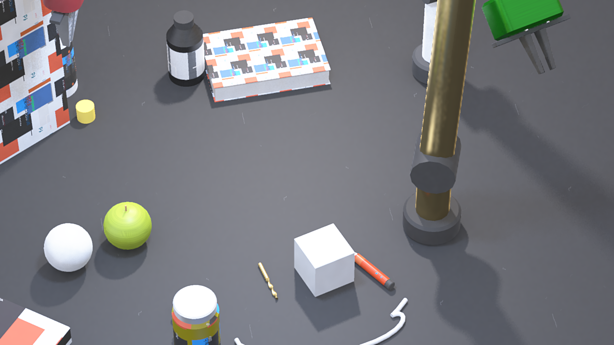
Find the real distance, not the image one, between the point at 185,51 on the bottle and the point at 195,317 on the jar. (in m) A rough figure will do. 0.6 meters
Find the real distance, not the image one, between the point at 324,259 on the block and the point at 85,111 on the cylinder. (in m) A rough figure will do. 0.5 meters
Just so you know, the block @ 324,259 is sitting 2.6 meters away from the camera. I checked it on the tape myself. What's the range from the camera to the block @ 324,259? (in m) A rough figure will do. 2.6 meters
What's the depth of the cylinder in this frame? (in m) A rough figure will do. 2.9 meters
